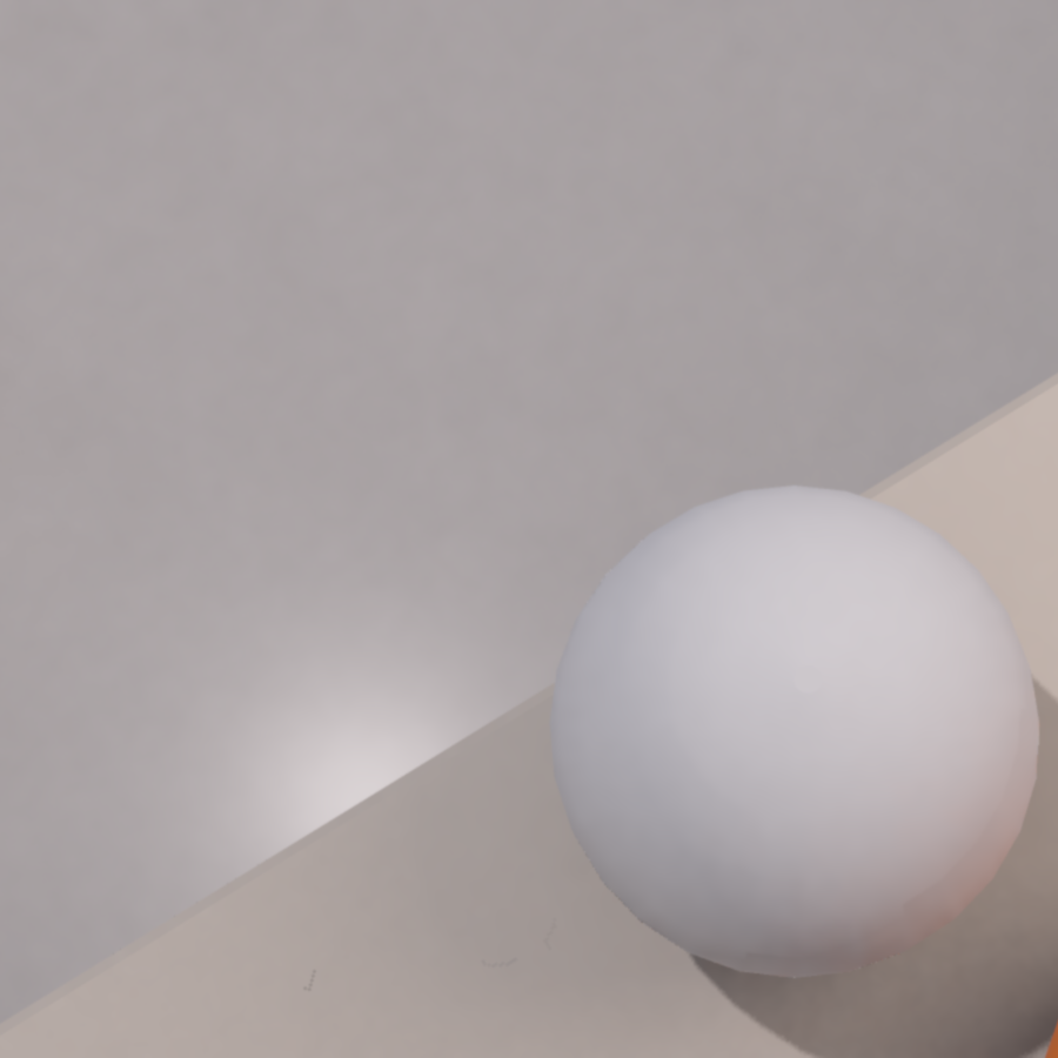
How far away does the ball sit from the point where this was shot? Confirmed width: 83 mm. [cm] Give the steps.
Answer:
Physical size ≈ 8.3 cm (your figure)
Opposite edges: (587, 856), (1003, 606)
Size in the image = sqrt((1003 - 587)^2 + (856 - 606)^2) = 485 px
Focal length ≈ 1820 px
Depth = focal length * physical size / size in the image = 1820 * 8.3 / 485 = 31.1 cm
